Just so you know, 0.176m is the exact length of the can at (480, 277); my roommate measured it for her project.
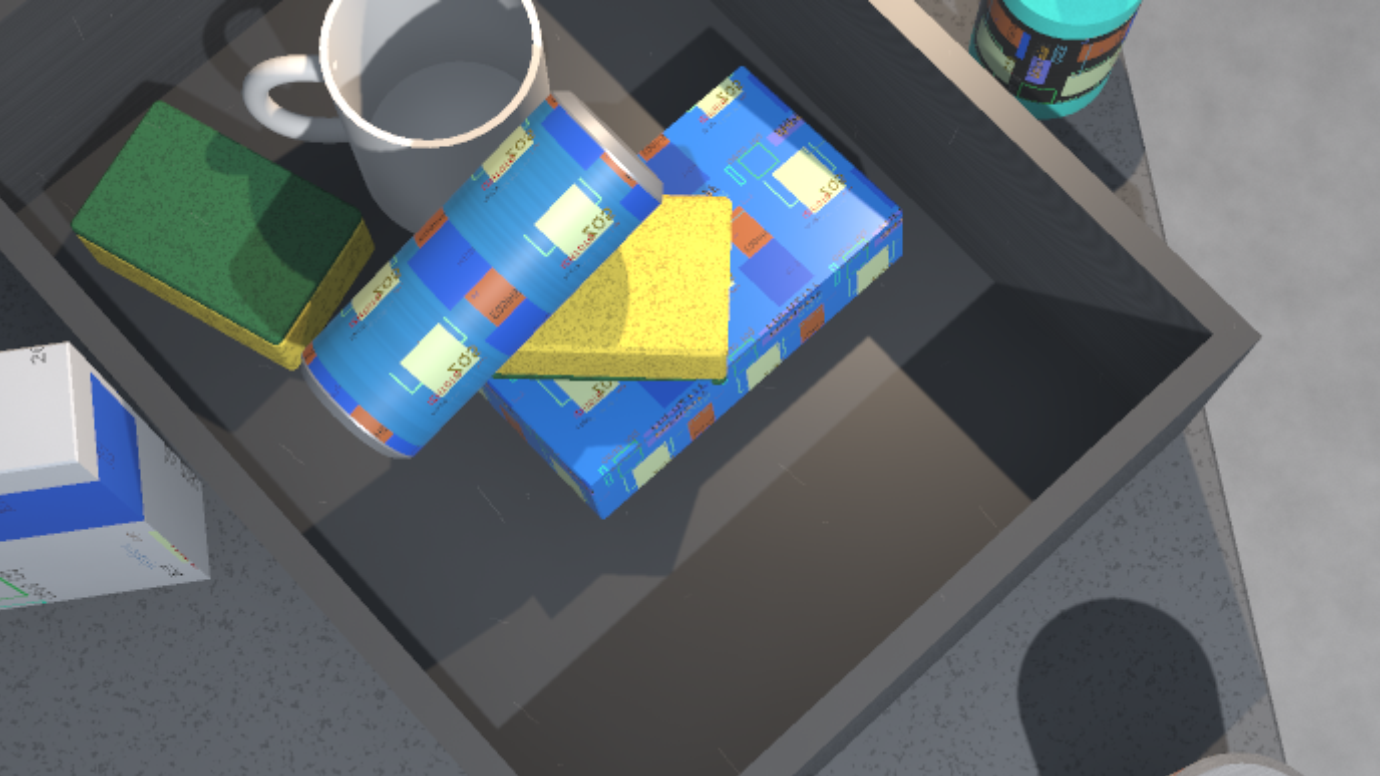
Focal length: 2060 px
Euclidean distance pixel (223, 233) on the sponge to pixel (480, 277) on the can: 0.211m
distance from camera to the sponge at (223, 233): 1.057m
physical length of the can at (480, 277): 0.176m
